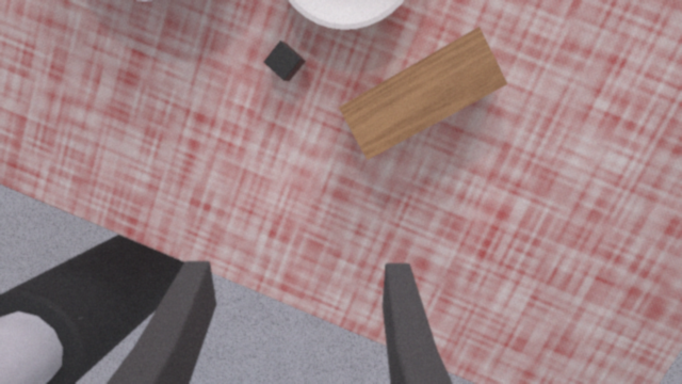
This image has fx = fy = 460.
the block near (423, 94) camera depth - 267mm
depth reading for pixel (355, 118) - 274mm
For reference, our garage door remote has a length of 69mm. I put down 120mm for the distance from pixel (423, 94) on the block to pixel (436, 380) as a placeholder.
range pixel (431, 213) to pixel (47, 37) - 292mm
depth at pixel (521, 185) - 307mm
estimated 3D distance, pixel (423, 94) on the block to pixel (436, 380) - 208mm
